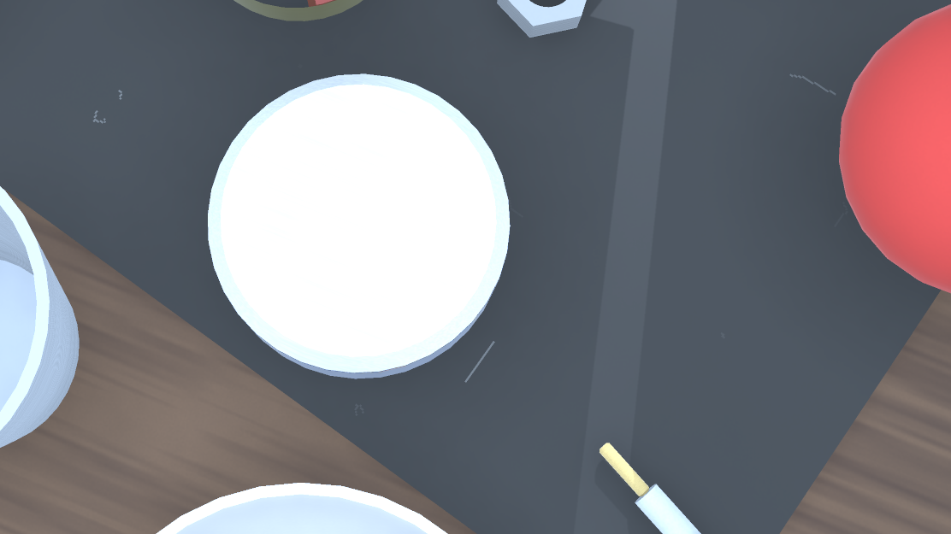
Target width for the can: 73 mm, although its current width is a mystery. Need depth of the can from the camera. 469 mm
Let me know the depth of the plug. 481 mm
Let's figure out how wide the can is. 85 mm
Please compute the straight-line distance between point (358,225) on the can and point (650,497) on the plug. 115 mm
